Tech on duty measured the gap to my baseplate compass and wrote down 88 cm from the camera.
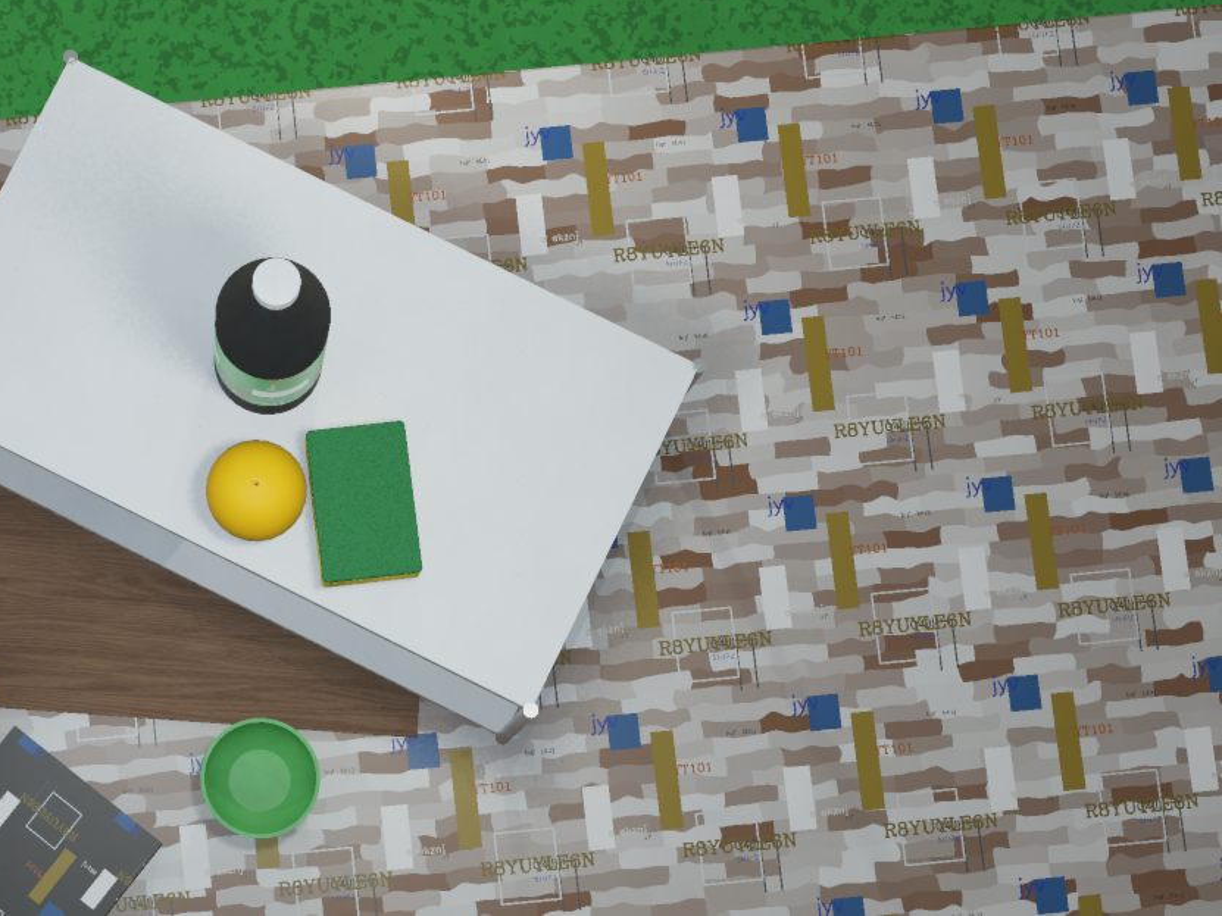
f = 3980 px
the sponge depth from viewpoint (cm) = 273
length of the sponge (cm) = 11
